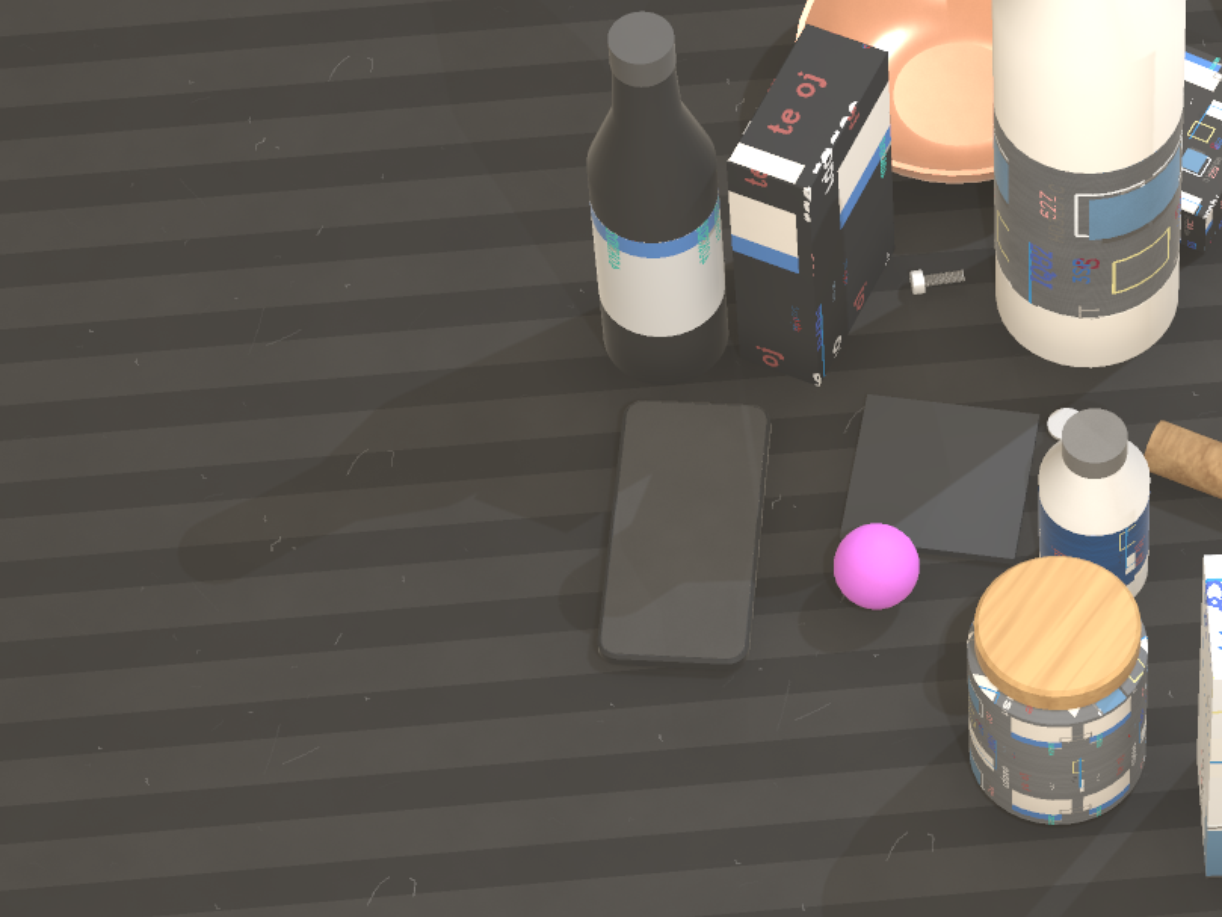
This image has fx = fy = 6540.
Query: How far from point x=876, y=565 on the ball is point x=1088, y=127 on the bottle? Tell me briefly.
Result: Roughly 0.23 m.
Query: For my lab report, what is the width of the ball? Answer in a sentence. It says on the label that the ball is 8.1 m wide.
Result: I think there's been a mix-up: it looks like 0.04 m, not 8.1 m.
